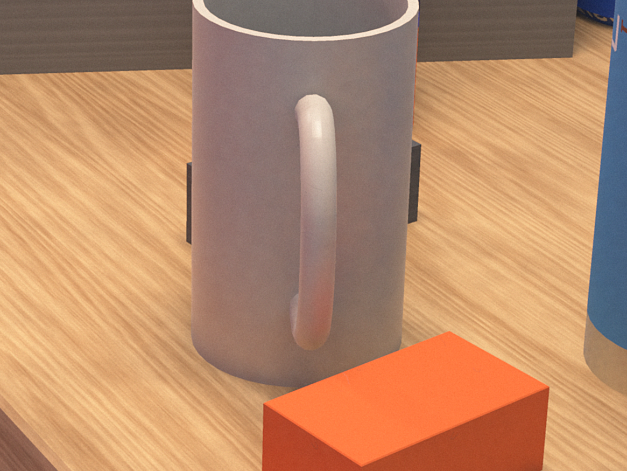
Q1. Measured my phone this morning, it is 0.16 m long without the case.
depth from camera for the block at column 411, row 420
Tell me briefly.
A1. 0.577 m, roughly.

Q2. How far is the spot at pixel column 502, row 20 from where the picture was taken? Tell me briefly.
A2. Estimated at 0.888 m.

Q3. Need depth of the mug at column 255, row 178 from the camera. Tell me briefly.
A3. Depth: 0.619 m.

